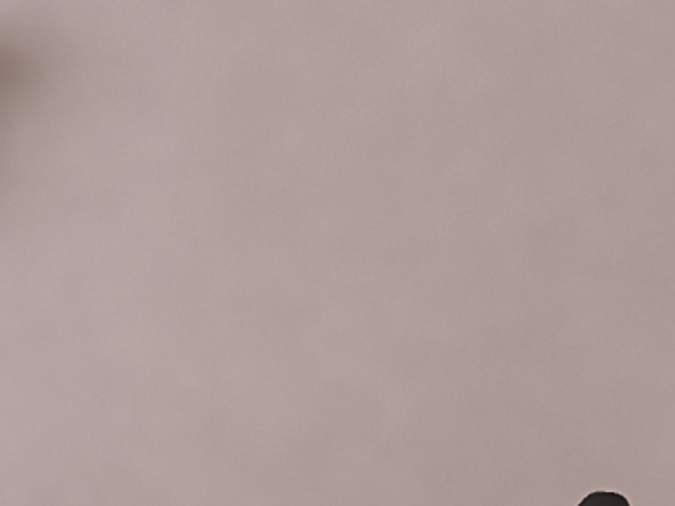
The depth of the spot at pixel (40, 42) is 21 cm.
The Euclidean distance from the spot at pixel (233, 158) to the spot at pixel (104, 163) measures 3 cm.
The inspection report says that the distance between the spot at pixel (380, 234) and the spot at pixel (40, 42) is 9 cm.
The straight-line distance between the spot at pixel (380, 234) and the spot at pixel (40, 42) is 9 cm.
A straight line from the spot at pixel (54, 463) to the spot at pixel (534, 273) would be 13 cm long.
